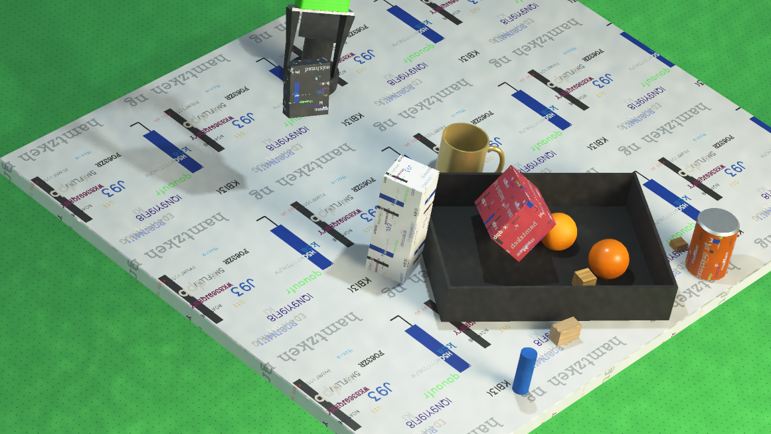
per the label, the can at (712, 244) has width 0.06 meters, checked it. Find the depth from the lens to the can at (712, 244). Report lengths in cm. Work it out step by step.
Real span = 6.0 cm (as stated)
Edges: (691, 238), (733, 250)
Span in pixels = √((733 - 691)² + (250 - 238)²) = 44 px
Focal length ≈ 3130 px
Depth = focal length · real span / span in pixels = 3130 · 6.0 / 44 = 426.8 cm
